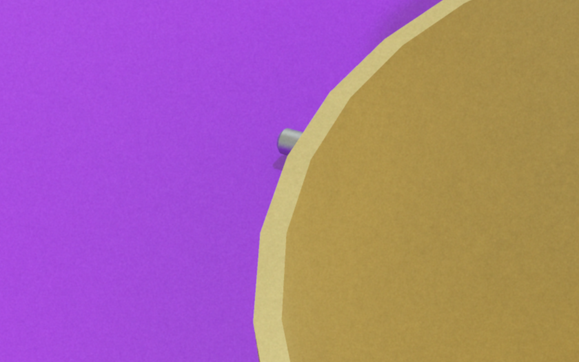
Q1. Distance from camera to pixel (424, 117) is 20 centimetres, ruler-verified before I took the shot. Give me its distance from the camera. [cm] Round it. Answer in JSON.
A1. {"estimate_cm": 20}

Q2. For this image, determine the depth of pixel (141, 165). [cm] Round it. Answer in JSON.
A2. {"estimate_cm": 33}

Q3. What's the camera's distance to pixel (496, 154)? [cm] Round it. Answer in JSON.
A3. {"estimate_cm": 22}

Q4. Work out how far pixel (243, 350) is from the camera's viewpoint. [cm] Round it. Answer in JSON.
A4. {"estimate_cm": 28}

